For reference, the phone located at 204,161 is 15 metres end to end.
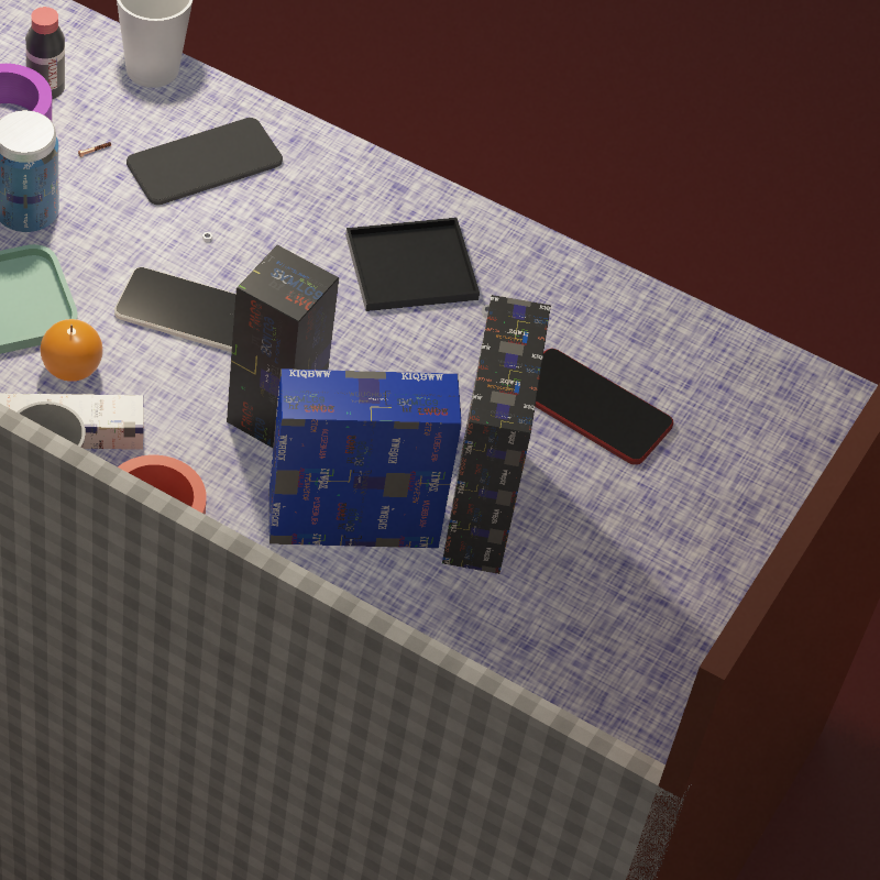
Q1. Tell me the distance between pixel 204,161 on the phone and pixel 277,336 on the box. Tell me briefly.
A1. Around 0.43 metres.

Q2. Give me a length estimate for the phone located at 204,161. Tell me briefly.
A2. It looks closer to 0.16 metres, so I'd double-check that 15 metres.

